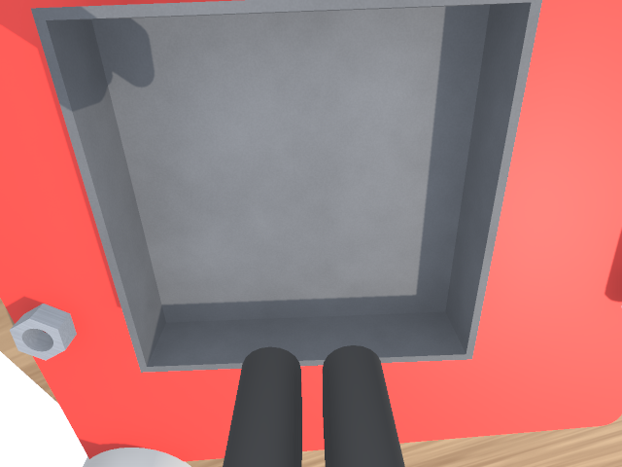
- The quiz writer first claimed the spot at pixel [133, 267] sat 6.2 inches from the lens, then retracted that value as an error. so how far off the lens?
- Roughly 7.7 inches
